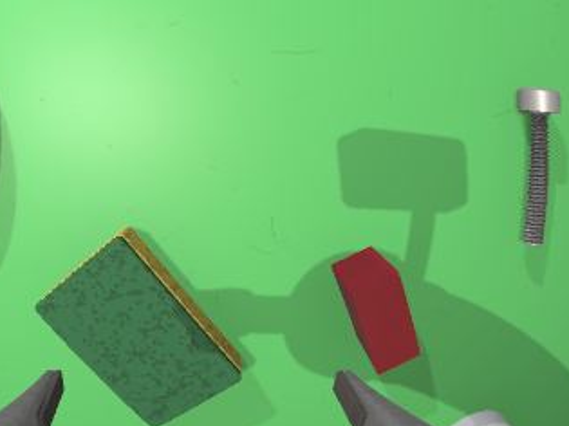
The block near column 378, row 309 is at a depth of 20.9 cm.
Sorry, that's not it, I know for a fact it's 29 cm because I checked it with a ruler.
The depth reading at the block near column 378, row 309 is 29 cm.
